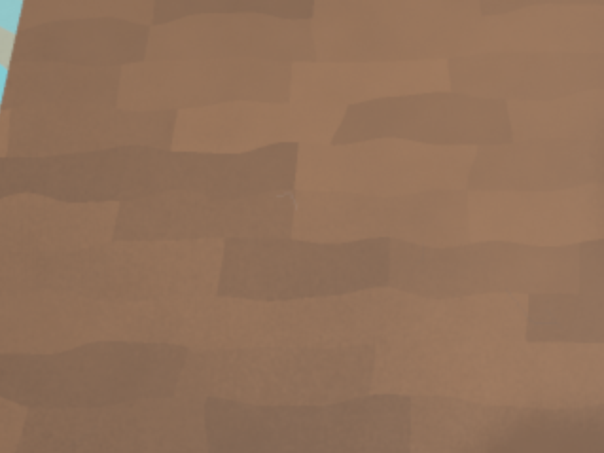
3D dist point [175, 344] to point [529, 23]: 14.1 centimetres
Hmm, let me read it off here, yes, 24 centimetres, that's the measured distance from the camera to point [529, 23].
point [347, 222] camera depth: 22.6 centimetres
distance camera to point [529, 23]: 24 centimetres
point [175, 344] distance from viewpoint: 22.2 centimetres
